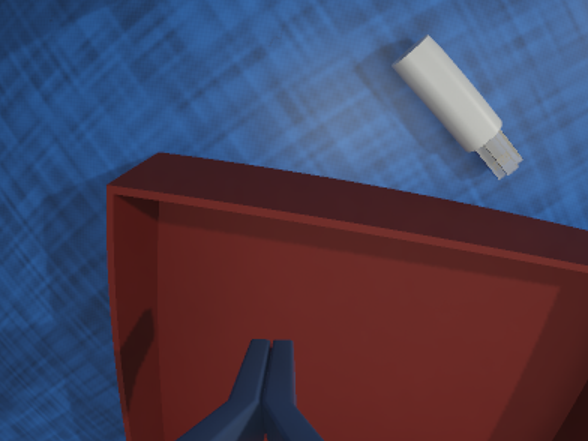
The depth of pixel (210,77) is 153 mm.
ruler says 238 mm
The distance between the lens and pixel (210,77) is 238 mm.
